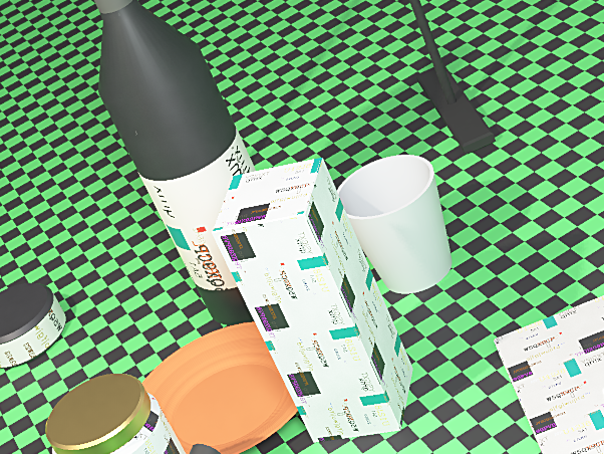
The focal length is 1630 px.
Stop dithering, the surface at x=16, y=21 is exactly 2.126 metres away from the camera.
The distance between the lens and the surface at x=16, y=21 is 2.126 metres.
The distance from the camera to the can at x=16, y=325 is 1.448 metres.
